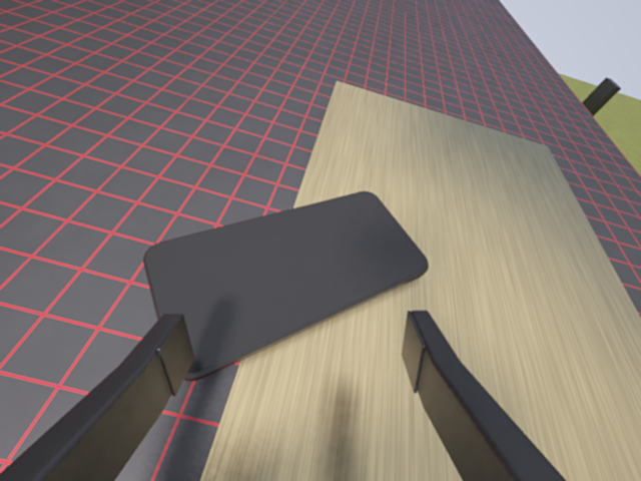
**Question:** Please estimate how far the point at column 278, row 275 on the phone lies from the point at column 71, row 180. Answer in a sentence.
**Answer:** That's roughly 14.1 cm.

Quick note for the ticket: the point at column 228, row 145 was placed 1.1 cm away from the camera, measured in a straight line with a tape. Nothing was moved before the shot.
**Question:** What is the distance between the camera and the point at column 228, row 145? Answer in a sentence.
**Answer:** It looks closer to 22.7 cm, so I'd double-check that 1.1 cm.

